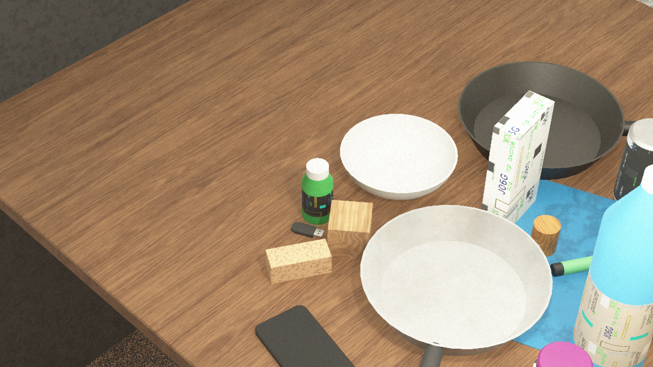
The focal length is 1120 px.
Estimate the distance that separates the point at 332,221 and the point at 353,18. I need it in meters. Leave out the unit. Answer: 0.53
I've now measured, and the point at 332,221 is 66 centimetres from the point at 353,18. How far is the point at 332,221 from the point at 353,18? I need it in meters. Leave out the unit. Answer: 0.66
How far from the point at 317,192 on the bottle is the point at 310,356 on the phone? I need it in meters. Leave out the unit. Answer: 0.29
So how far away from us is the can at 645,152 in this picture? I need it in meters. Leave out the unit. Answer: 1.82
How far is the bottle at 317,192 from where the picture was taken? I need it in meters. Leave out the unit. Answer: 1.84
